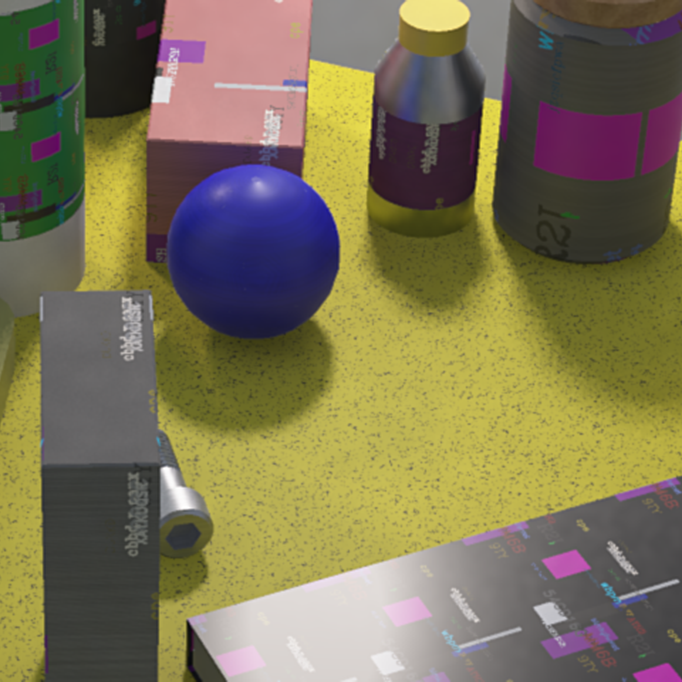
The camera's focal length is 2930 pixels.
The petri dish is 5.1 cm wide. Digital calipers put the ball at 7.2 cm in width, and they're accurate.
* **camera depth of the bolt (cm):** 111.9
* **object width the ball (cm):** 7.2
